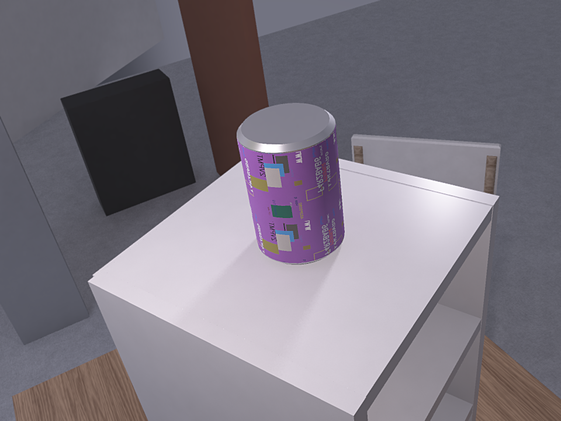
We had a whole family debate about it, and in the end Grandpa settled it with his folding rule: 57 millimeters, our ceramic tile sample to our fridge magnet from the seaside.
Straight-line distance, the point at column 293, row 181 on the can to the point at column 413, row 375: 234 millimeters.
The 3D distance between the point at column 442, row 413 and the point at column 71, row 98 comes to 2638 millimeters.
